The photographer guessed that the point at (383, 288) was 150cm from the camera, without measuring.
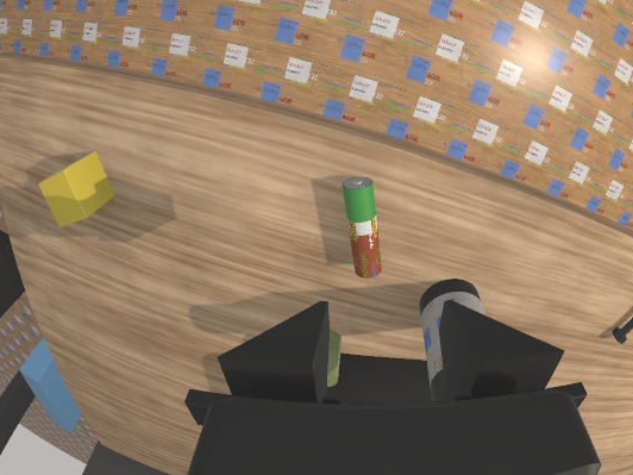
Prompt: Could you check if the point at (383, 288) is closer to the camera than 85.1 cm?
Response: Yes.

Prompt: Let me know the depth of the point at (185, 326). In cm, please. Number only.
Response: 31.8

